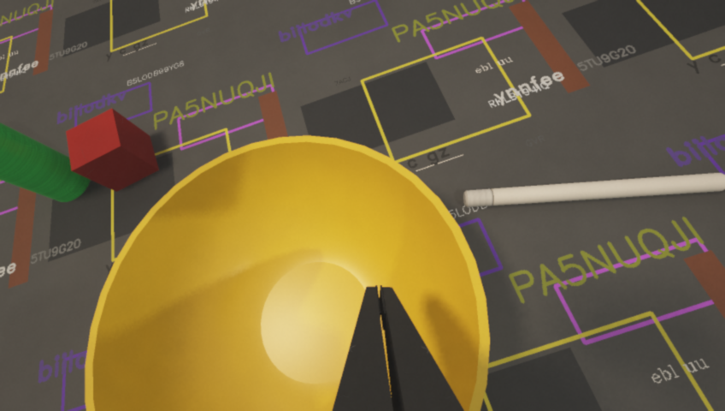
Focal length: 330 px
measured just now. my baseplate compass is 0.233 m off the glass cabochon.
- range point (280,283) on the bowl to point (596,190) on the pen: 0.163 m
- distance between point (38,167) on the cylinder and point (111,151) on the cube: 0.046 m
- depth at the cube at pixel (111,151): 0.188 m
